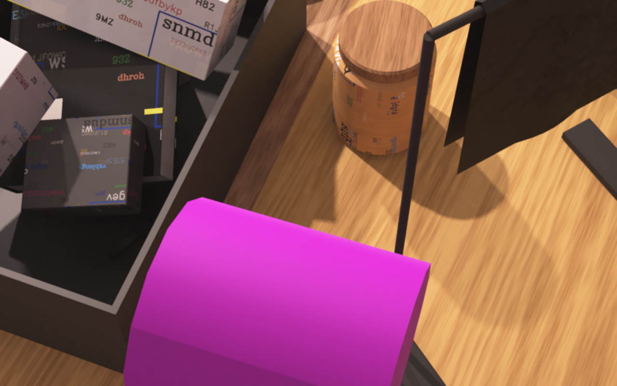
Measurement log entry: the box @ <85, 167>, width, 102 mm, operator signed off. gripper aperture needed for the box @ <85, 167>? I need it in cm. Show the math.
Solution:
Physical span = 10.2 cm, as given
There's nothing to calculate: the width is 10.2 cm.
